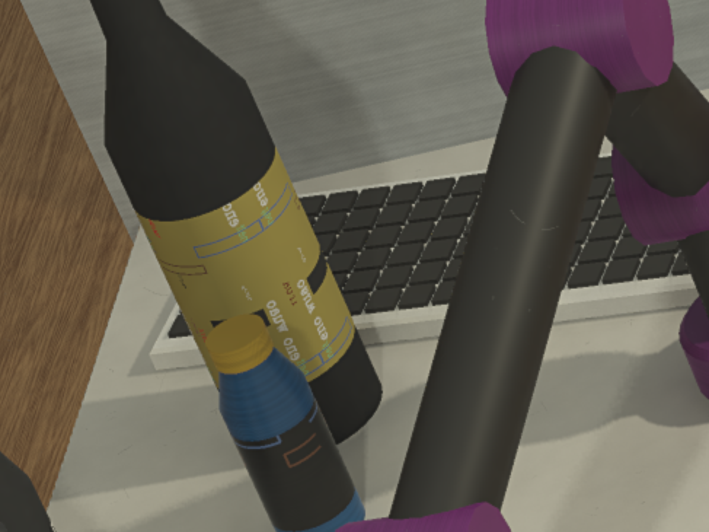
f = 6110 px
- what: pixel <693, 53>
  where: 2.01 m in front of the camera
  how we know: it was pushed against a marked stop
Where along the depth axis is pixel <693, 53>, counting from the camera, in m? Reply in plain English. The stated value is 2.01 m.
